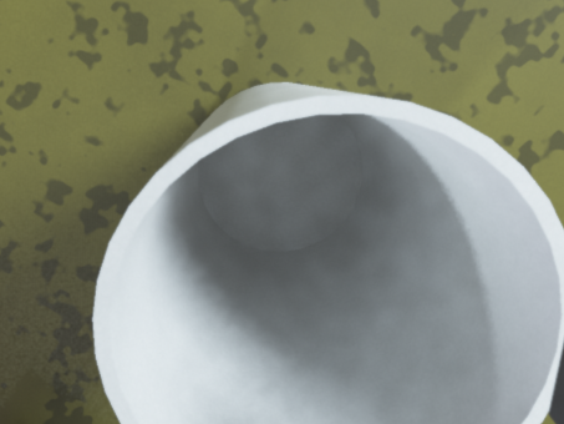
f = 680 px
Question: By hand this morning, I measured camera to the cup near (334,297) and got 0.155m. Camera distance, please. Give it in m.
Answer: 0.155m

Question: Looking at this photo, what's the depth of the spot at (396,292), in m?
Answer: 0.142m

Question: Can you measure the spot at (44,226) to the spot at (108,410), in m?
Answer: 0.058m

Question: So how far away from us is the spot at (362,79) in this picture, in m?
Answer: 0.169m

